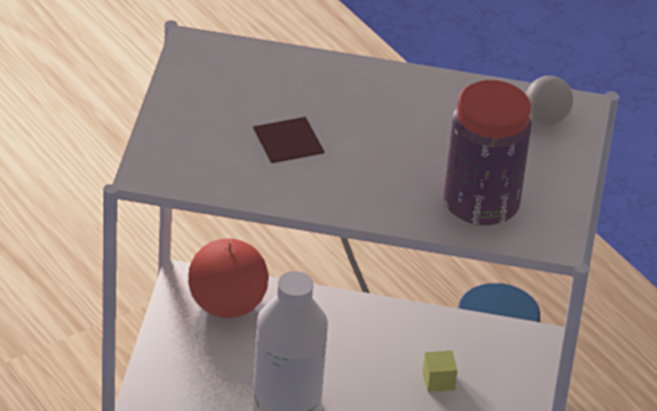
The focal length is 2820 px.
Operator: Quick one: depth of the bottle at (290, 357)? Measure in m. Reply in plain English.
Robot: The camera depth at the bottle at (290, 357) is 2.37 metres.
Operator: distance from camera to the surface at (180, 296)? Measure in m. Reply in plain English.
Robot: The z-distance from the camera to the surface at (180, 296) is 2.55 metres.
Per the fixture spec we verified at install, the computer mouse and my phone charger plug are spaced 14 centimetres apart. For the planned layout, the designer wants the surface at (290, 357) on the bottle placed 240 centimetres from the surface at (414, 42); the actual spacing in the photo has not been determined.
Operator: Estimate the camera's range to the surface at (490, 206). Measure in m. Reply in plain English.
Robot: Relative to the camera, the surface at (490, 206) sits at a depth of 2.21 metres.
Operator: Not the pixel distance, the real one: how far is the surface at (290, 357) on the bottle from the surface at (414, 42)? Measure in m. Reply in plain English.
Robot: Going straight from the surface at (290, 357) on the bottle to the surface at (414, 42) covers 2.19 metres.
